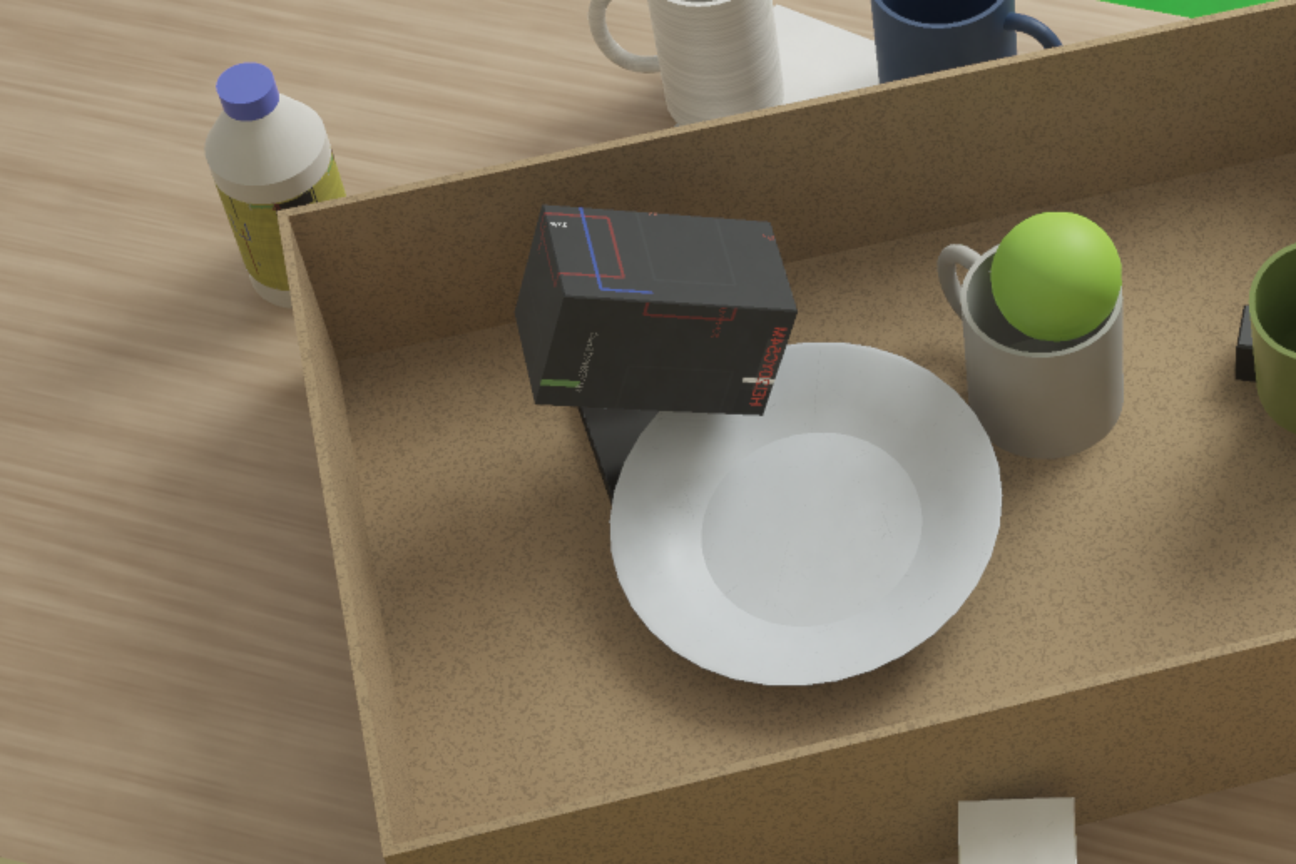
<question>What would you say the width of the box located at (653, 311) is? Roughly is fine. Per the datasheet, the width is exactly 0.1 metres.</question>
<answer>0.1 metres</answer>
